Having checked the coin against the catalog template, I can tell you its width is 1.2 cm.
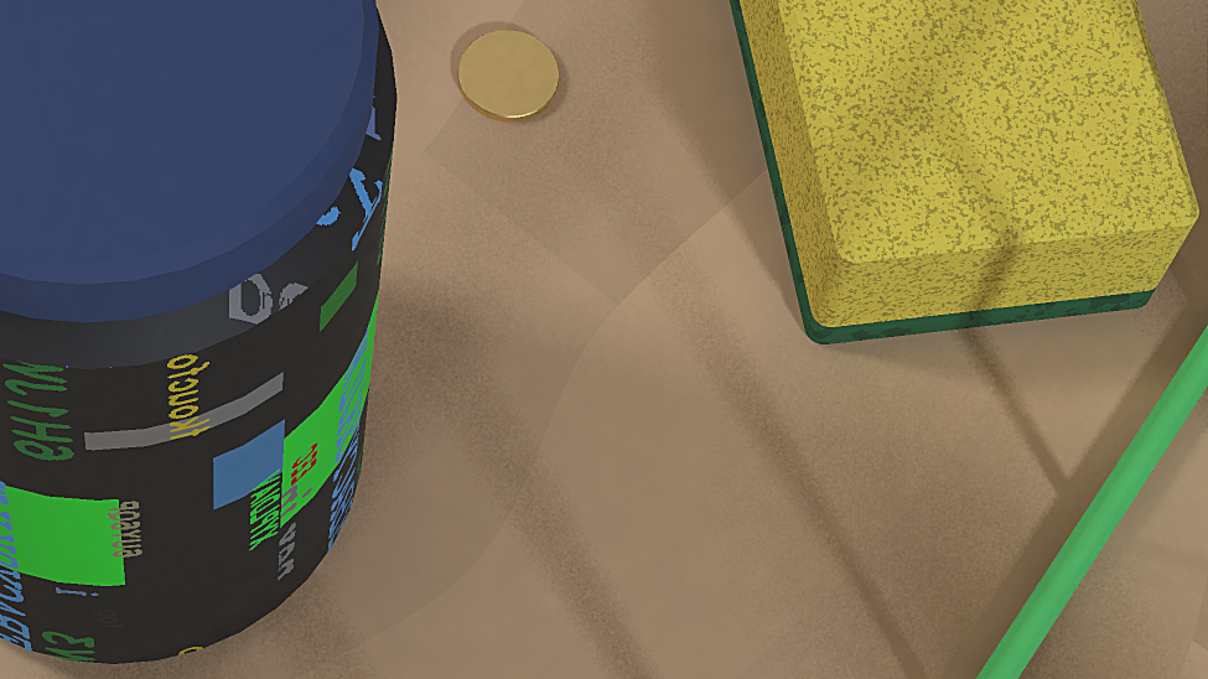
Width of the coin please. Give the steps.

Physical span = 1.2 cm, as given
Answer: 1.2 cm
